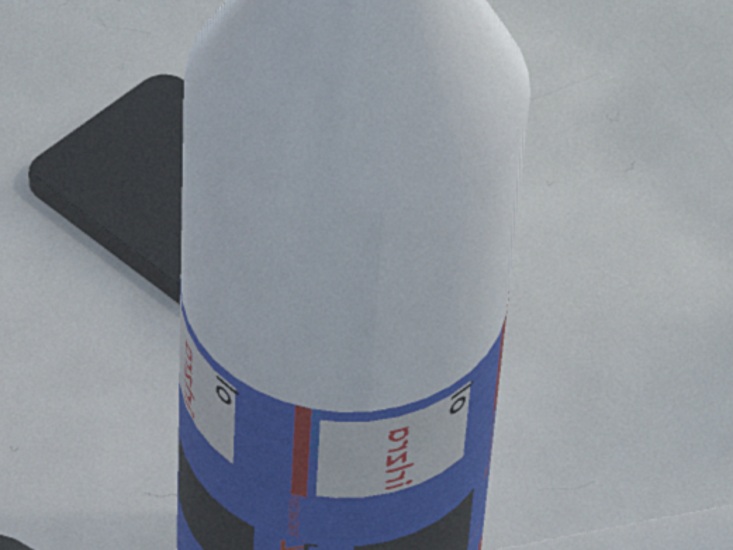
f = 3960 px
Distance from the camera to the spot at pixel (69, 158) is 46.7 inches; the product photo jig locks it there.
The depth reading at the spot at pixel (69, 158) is 46.7 inches.
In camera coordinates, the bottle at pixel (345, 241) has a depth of 35.7 inches.
